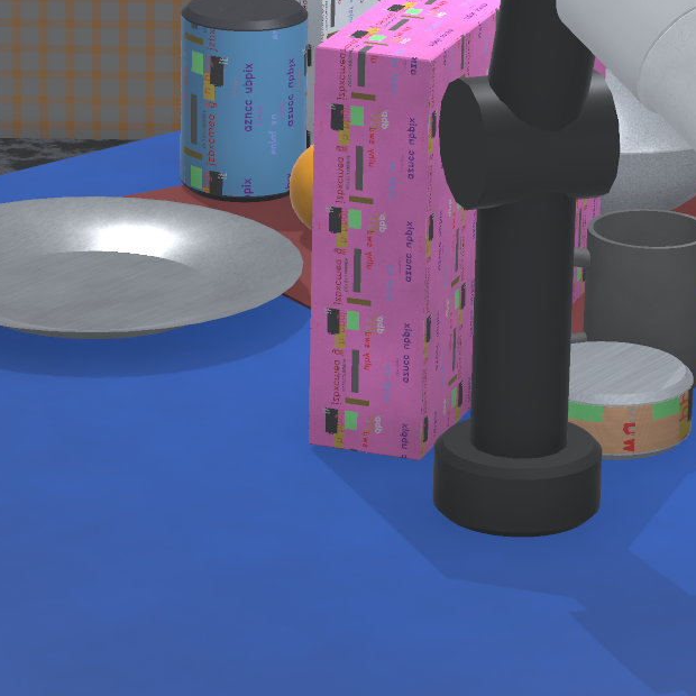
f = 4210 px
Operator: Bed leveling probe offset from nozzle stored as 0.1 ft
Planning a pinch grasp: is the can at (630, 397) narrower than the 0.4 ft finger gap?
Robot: yes
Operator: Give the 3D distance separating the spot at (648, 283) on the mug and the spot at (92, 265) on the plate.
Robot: 1.2 ft
